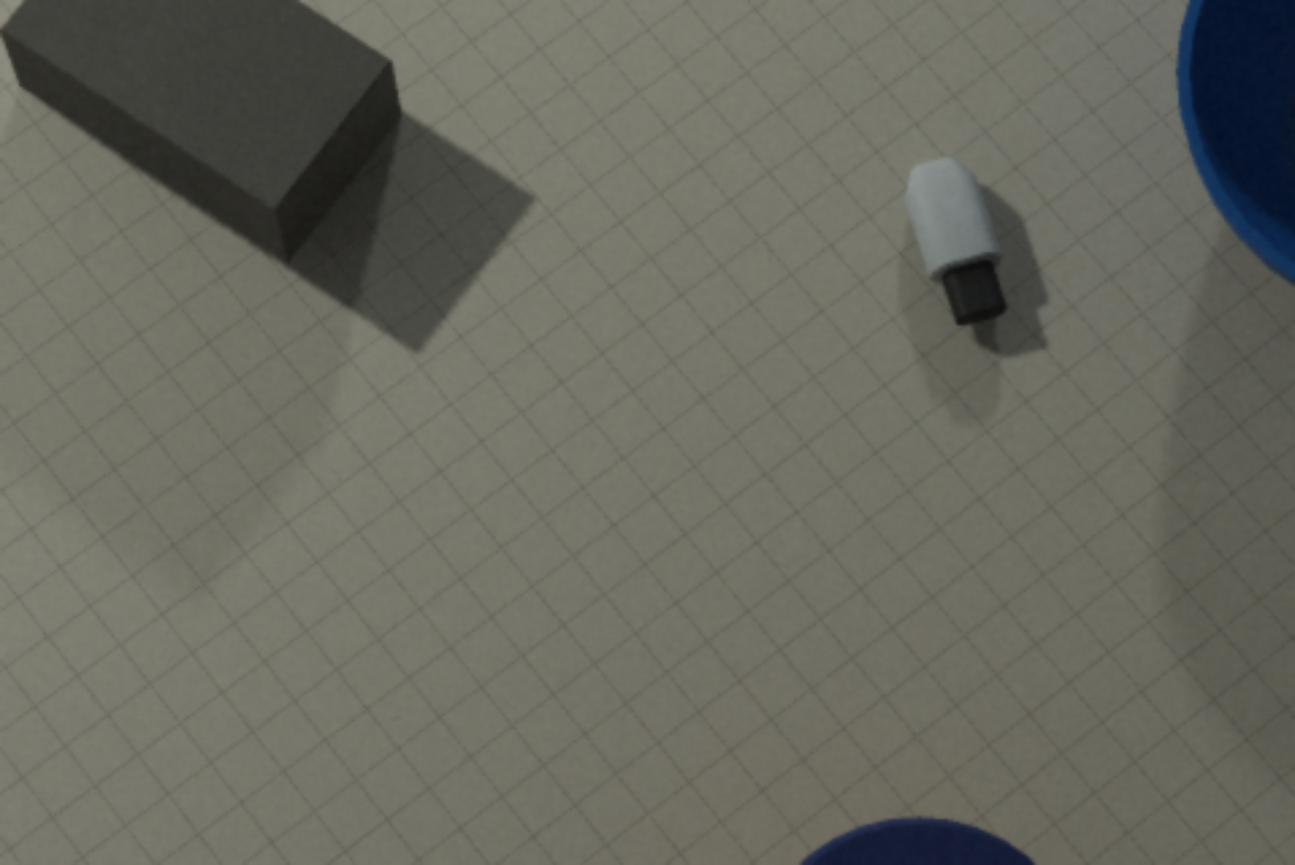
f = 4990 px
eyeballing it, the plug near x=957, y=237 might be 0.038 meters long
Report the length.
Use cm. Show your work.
Distance ≈ 115.3 cm
Edges: (932, 163), (982, 318)
Span in pixels = √((982 − 932)² + (318 − 163)²) = 163 px
Real span = distance × span in pixels ÷ focal length = 115.3 × 163 ÷ 4990 = 3.8 cm
